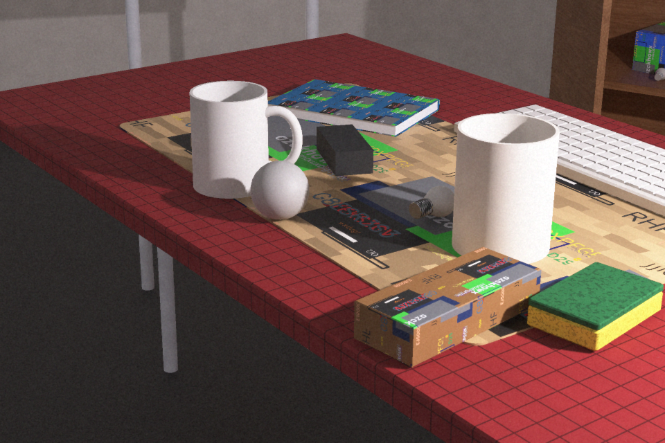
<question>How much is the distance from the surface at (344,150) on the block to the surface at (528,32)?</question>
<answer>2850 mm</answer>
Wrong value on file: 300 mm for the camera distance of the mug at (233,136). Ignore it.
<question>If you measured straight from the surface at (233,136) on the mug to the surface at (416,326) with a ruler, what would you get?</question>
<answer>376 mm</answer>
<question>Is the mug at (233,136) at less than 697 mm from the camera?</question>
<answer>no</answer>
